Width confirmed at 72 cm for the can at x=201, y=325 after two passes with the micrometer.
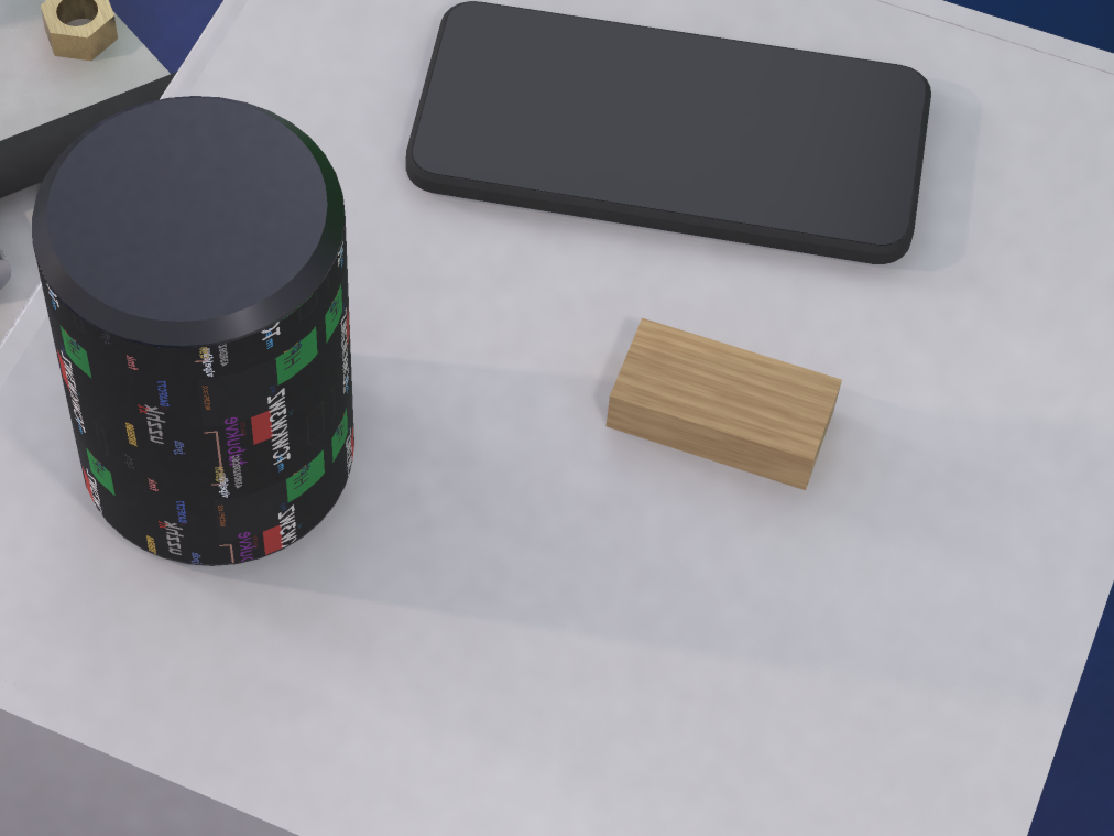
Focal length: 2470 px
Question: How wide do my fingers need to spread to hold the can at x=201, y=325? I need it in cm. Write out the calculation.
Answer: 72 cm can't be right, so I'll go by the picture.
Depth ≈ 59.4 cm
Opposite edges: (58, 362), (348, 298)
Span in pixels = √((348 − 58)² + (362 − 298)²) = 297 px
Physical span = depth × span in pixels ÷ focal length = 59.4 × 297 ÷ 2470 = 7.1 cm
